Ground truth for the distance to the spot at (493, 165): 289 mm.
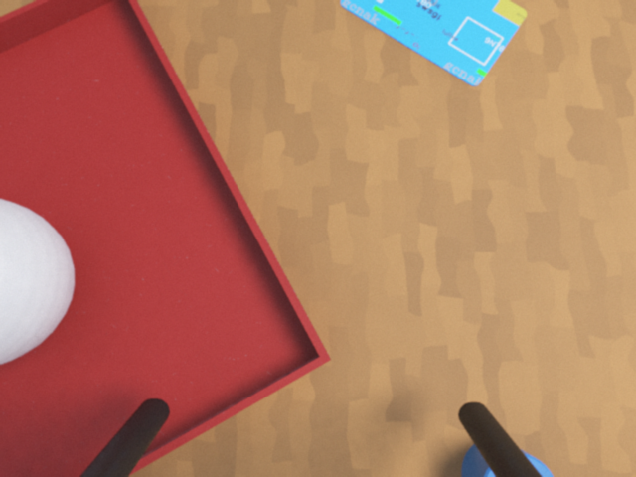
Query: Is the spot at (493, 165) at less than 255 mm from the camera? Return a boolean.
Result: False
